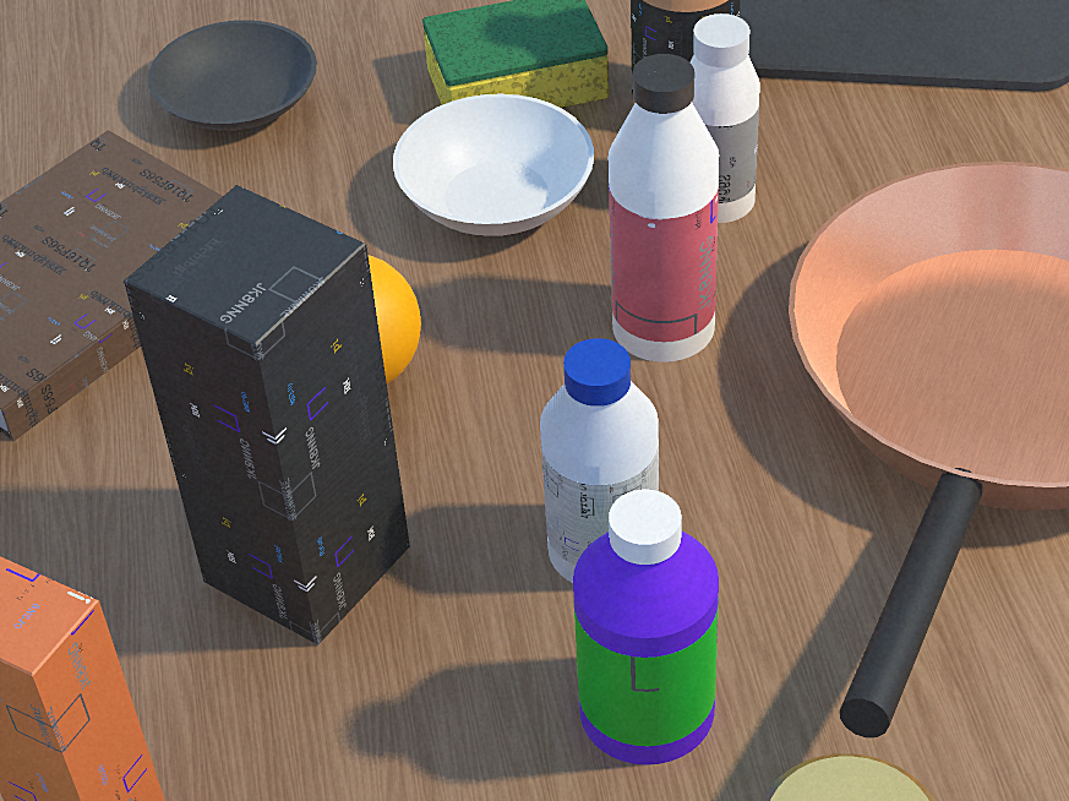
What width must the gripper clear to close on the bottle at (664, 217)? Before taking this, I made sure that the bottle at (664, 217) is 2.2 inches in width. 2.2 inches
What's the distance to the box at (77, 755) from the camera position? approximately 32.3 inches
